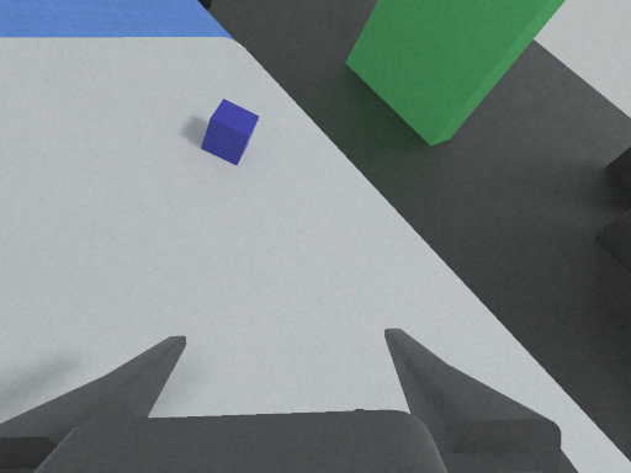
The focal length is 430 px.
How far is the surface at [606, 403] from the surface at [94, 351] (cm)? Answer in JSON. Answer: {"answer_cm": 151.9}
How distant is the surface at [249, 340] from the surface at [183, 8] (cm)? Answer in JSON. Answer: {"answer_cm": 32.5}
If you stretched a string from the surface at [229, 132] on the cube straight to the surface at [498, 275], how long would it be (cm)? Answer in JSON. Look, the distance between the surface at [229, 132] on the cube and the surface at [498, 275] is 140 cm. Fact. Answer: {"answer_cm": 140}
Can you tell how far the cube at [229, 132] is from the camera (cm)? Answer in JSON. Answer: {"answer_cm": 28.1}
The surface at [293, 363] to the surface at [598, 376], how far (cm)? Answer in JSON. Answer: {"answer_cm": 152}
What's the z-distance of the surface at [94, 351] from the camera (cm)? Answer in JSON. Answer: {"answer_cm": 18.8}
